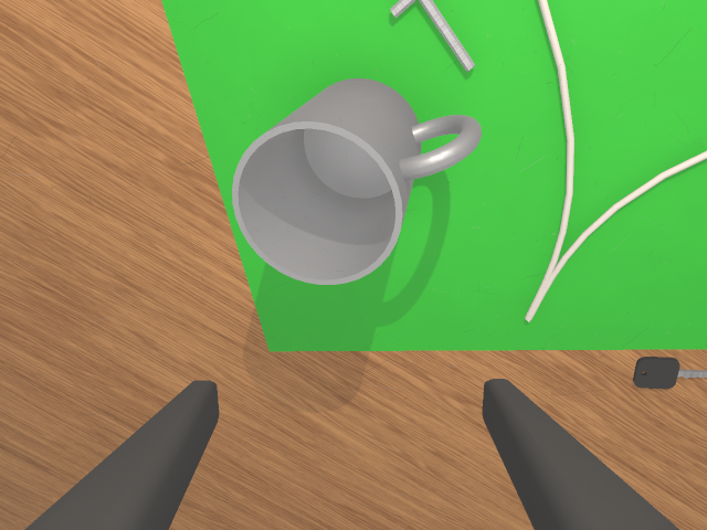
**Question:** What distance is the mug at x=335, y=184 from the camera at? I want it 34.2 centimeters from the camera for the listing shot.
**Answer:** 32.7 centimeters

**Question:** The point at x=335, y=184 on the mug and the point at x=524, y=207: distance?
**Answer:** 12.4 centimeters

